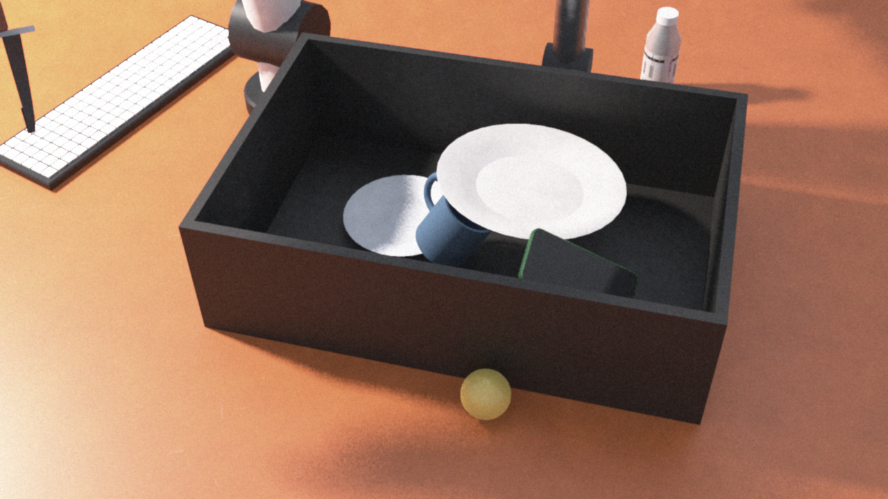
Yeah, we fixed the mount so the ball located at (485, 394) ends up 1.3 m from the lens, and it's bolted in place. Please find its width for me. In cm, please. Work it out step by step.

Distance from the camera = 130.0 cm (your figure)
Edges: (467, 376), (503, 411)
Size in pixels = sqrt((503 - 467)**2 + (411 - 376)**2) = 50 px
Focal length ~ 1040 px
Real size = distance from the camera * size in pixels / focal length = 130.0 * 50 / 1040 = 6.2 cm
